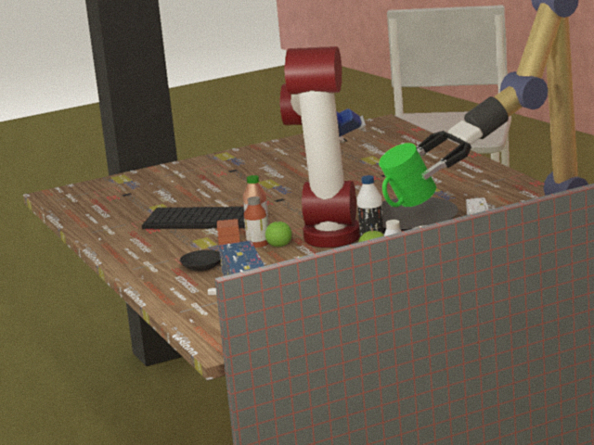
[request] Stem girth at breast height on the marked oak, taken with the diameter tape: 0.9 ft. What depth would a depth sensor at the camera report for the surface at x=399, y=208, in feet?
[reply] 13.1 ft
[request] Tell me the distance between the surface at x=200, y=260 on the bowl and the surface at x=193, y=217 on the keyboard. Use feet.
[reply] 0.9 ft
